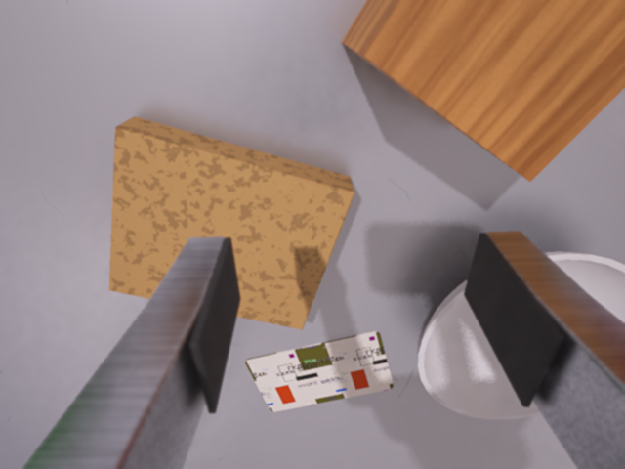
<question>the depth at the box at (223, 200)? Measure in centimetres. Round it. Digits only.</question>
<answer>16</answer>
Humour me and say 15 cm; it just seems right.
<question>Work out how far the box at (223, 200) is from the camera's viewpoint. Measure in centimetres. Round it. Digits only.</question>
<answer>16</answer>
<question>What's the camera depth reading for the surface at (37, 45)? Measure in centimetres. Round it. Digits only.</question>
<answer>14</answer>
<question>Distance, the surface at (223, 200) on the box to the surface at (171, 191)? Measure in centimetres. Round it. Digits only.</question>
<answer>2</answer>
